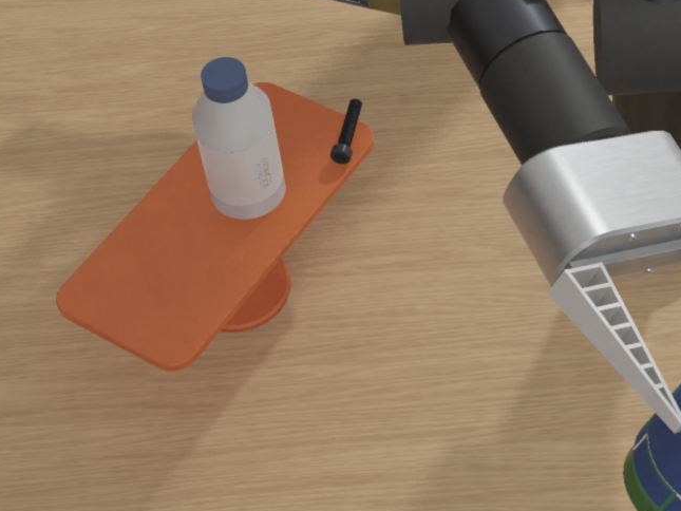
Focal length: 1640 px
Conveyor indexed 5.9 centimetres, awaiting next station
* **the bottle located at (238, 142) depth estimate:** 109.5 centimetres
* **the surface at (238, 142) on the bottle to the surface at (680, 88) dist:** 29.4 centimetres
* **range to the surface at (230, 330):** 120.6 centimetres
